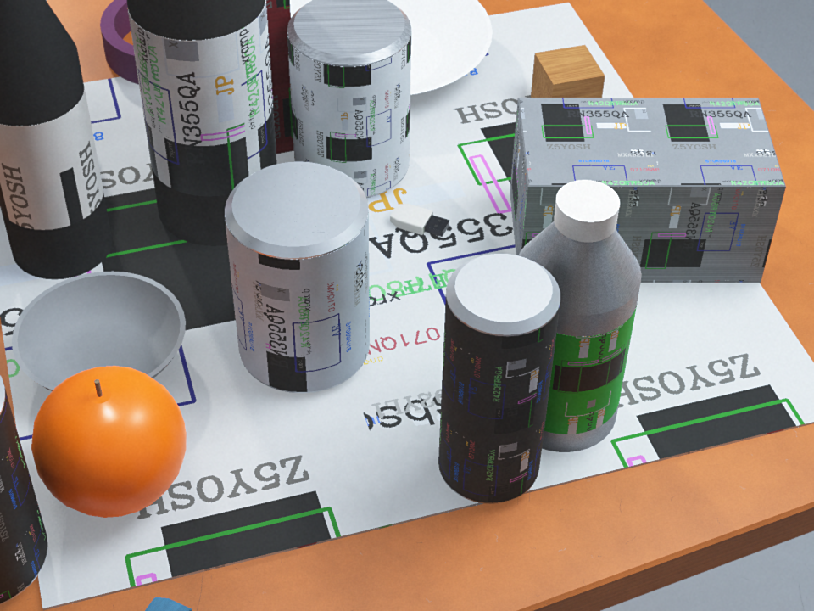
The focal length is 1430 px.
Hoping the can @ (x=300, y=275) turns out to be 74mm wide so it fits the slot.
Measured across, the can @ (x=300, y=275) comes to 72mm.
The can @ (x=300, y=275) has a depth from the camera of 718mm.
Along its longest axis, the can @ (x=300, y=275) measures 126mm.
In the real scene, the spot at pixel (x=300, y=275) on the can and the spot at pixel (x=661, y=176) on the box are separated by 222mm, point to point.
